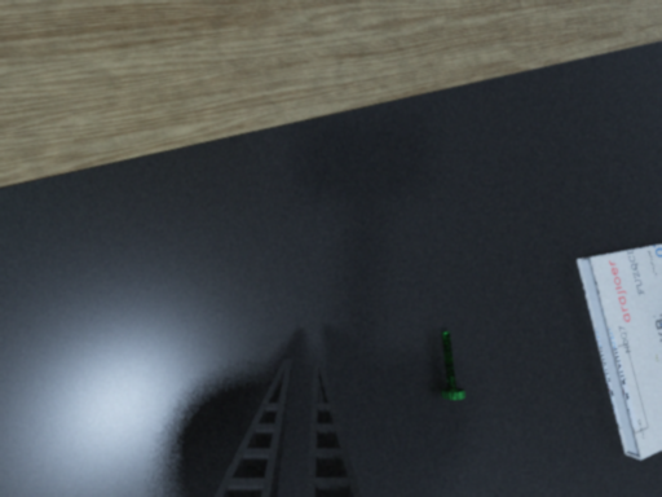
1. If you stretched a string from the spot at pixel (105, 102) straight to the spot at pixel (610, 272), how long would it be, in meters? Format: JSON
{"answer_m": 1.29}
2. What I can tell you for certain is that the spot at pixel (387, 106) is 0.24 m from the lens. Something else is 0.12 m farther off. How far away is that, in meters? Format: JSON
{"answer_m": 0.36}
